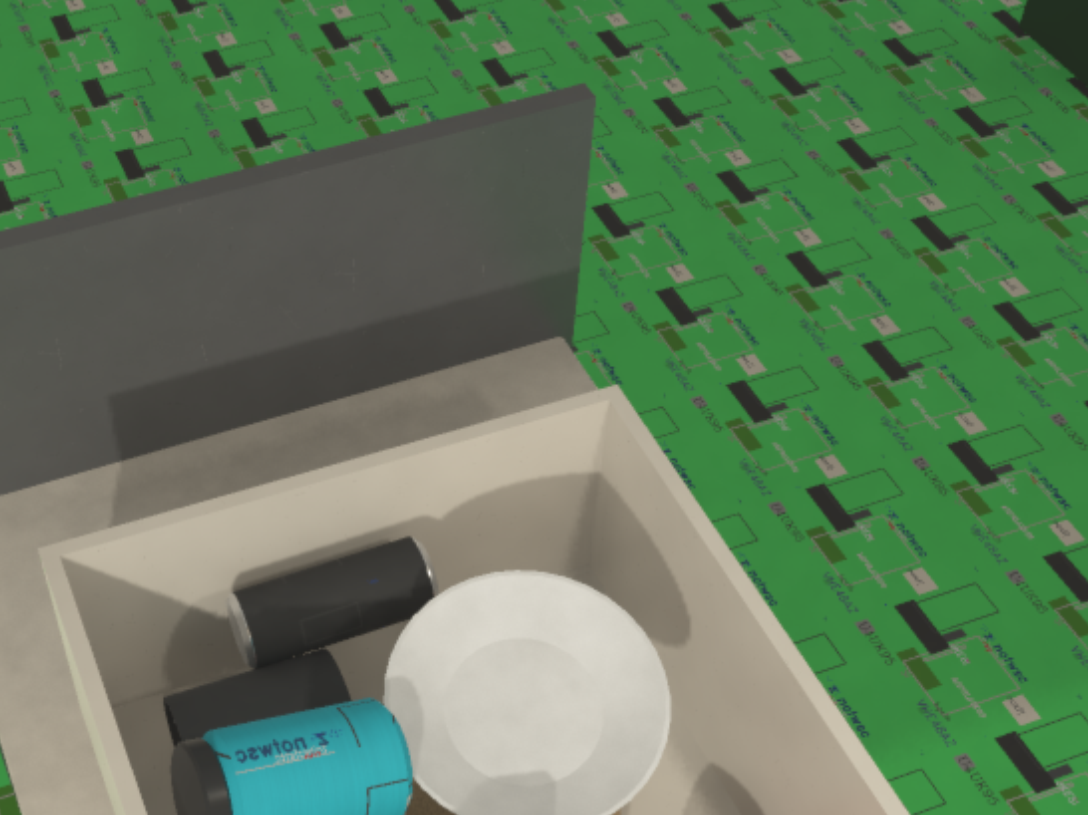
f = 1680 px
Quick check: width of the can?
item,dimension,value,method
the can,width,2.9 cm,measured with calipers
2.9 cm
